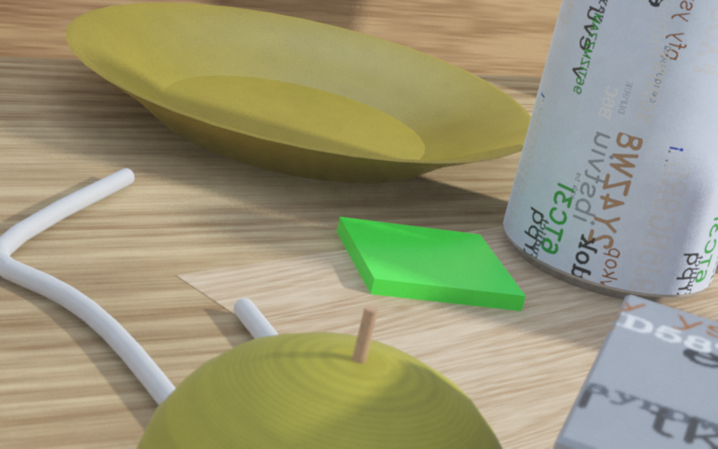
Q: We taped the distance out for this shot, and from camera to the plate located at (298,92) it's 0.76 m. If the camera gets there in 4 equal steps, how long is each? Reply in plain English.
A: Going by the figure you gave, it's 0.19 m.
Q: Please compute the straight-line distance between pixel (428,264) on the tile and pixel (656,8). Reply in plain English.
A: Straight line: 0.118 m.
